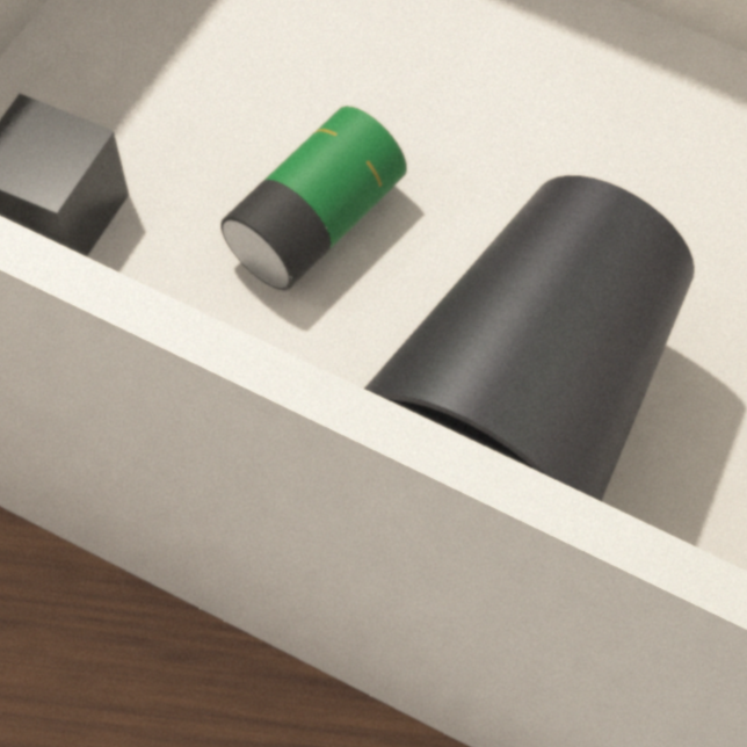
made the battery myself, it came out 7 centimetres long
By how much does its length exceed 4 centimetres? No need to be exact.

3 centimetres

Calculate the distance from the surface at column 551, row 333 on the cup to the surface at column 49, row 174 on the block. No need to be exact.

20 centimetres

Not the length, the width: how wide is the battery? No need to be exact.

3 centimetres

